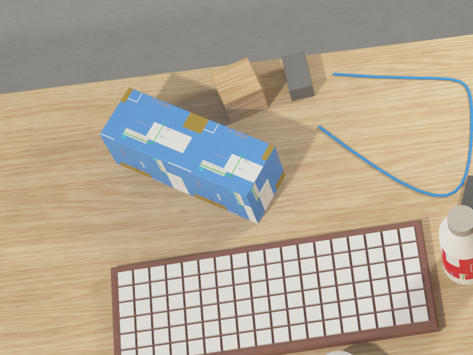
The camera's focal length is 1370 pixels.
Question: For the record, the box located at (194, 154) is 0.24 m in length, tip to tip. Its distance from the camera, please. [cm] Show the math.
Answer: Physical size: about 24.0 cm (from the question)
Opposite edges: (109, 118), (276, 189)
Size in the image = sqrt((276 - 109)^2 + (189 - 118)^2) = 181 px
Distance = focal length * physical size / size in the image = 1370 * 24.0 / 181 = 181.7 cm
